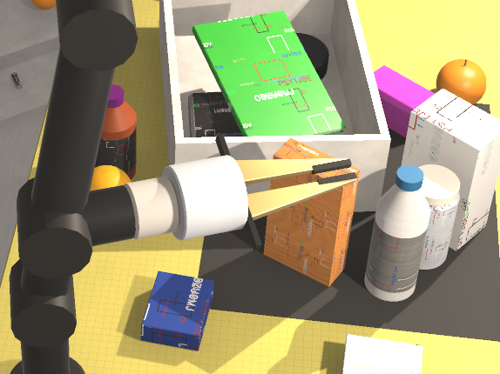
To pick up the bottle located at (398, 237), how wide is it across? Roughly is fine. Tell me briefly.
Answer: Maybe 6 cm.
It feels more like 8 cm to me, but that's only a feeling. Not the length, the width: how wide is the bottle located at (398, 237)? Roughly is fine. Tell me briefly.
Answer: Approximately 6 cm.
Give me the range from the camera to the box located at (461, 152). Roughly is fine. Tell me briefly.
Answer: 162 cm from the camera.
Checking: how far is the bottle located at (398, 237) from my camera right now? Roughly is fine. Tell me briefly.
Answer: 158 cm, roughly.
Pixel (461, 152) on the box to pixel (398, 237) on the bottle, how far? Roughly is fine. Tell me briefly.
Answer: About 13 cm apart.
